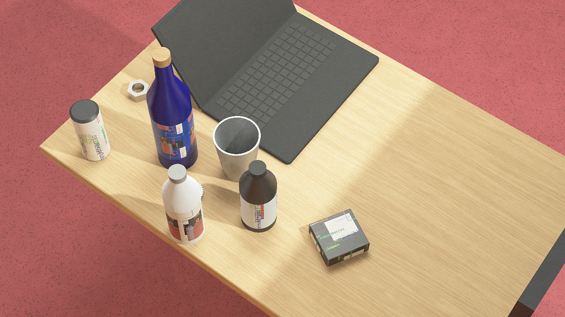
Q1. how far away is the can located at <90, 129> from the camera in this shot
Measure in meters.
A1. Around 1.55 m.

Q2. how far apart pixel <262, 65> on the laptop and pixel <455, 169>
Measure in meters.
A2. The distance is about 0.44 m.

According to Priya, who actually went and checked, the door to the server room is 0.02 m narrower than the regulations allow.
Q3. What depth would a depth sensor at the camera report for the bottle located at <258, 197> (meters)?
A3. The bottle located at <258, 197> sits about 1.46 m away.

